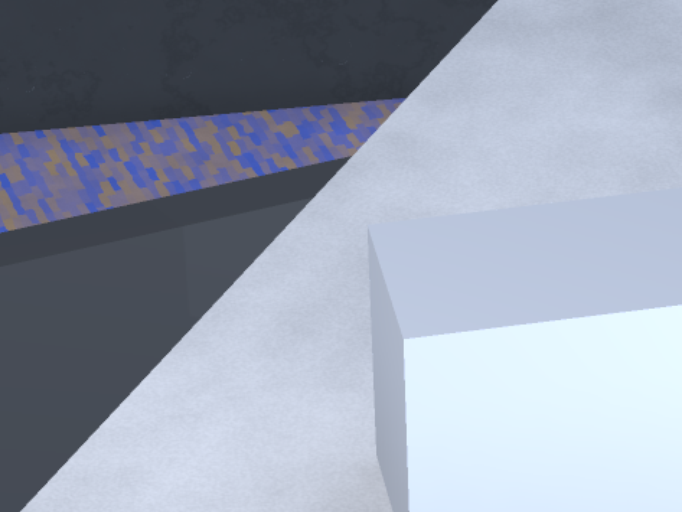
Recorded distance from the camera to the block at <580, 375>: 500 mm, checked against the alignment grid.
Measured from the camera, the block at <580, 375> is 500 mm away.
